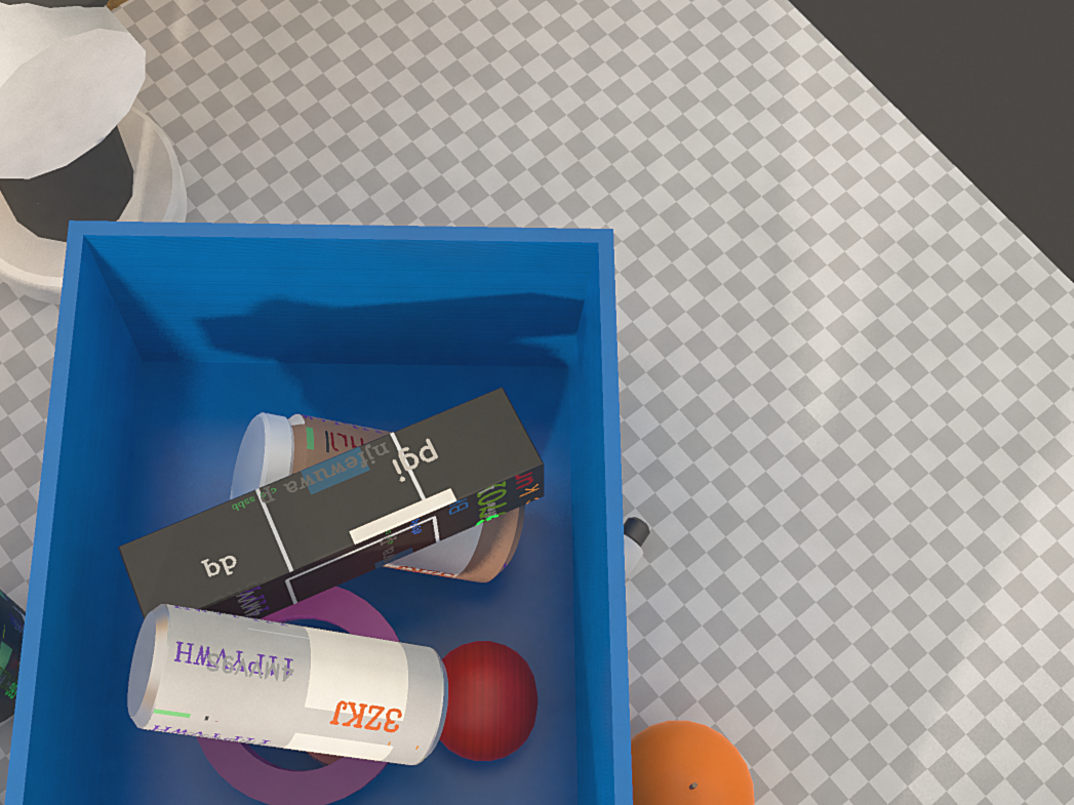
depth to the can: 66.4 centimeters
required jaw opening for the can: 5.2 centimeters
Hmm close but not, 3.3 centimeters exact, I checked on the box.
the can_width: 3.3 centimeters
